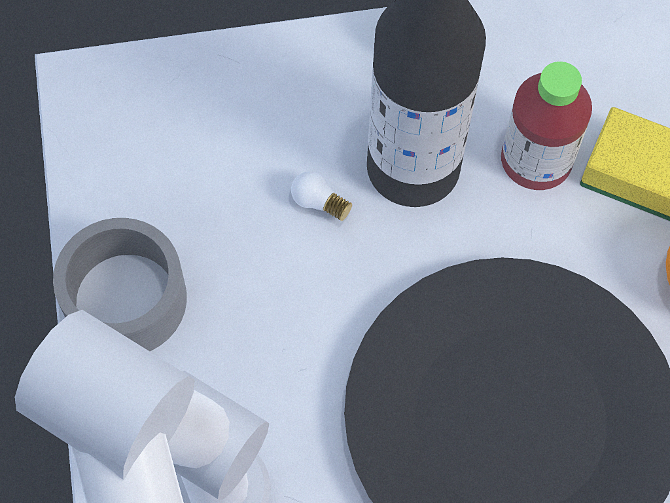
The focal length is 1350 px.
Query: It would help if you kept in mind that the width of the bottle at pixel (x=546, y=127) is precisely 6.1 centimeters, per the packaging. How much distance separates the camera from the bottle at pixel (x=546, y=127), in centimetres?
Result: 106.7 cm
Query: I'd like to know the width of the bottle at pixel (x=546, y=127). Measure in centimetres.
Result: 6.1 cm
